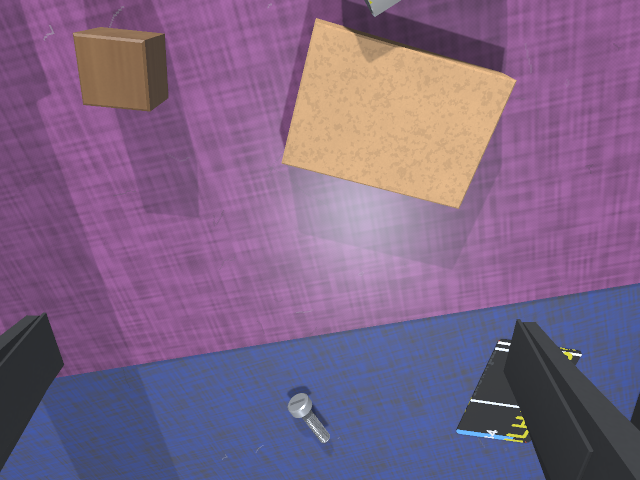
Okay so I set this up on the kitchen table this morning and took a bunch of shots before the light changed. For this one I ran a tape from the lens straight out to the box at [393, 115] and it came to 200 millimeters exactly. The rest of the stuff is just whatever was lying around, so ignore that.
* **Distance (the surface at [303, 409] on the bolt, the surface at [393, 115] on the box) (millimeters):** 191
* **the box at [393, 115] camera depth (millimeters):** 200
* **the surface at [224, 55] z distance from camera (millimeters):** 209
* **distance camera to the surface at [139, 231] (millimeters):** 252
